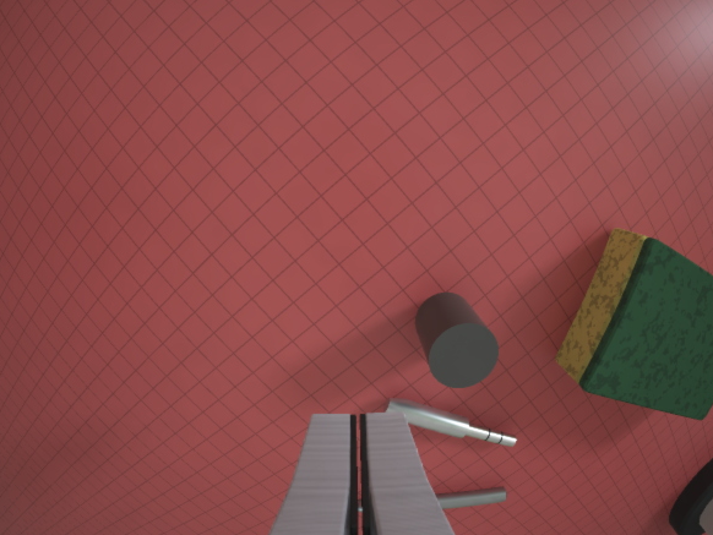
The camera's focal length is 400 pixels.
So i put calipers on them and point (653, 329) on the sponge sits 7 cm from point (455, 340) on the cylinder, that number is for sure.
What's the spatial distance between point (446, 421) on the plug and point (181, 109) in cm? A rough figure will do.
13 cm
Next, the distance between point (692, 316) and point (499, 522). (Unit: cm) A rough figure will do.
12 cm
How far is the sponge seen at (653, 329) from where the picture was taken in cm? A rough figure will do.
10 cm
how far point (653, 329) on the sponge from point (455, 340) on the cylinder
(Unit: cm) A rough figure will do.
7 cm
